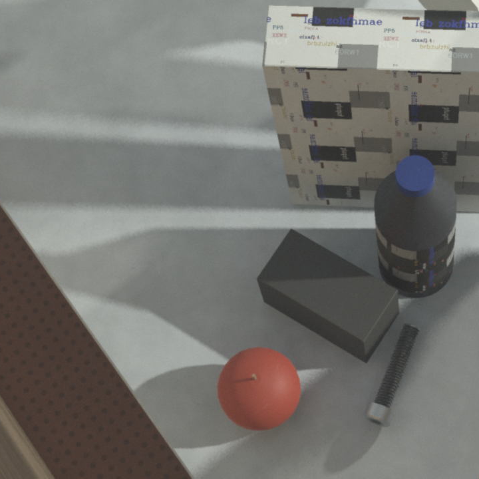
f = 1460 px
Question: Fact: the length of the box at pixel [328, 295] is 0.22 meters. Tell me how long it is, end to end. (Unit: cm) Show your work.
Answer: Real size ≈ 22.0 cm, as given
So the length is 22.0 cm.
